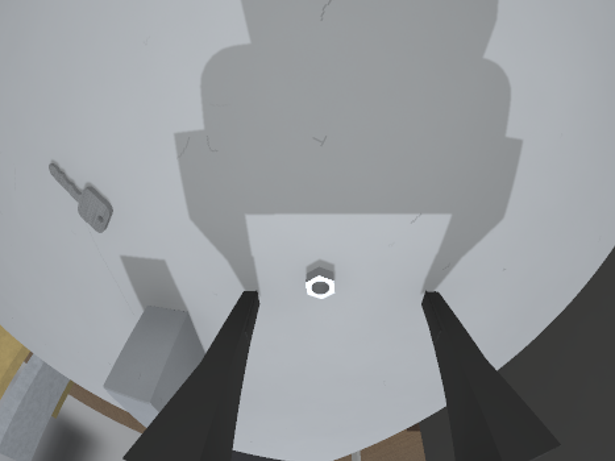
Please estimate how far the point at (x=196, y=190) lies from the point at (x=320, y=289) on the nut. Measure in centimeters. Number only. 7.3
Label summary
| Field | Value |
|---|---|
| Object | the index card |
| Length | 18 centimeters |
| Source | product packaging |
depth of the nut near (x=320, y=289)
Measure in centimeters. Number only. 13.1
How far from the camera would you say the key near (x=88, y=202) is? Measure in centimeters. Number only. 11.2
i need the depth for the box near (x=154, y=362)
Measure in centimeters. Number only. 11.7
